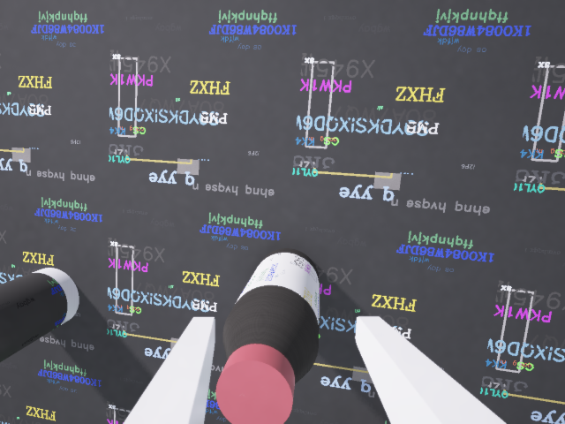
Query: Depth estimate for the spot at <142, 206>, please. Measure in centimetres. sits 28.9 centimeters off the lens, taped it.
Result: 28.9
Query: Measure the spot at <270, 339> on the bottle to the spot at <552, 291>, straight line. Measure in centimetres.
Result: 22.2
